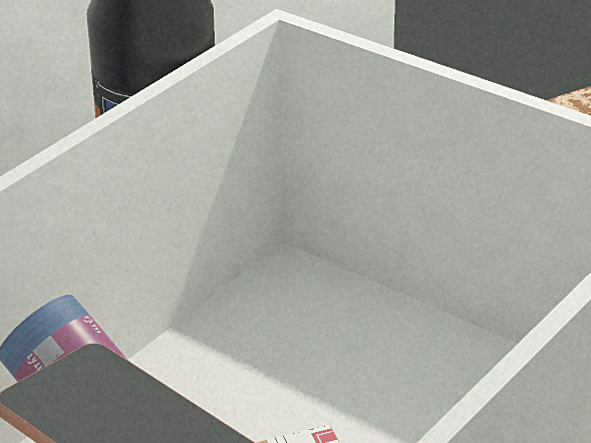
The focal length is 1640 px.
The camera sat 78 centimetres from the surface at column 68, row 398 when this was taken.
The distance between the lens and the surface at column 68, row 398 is 78 centimetres.
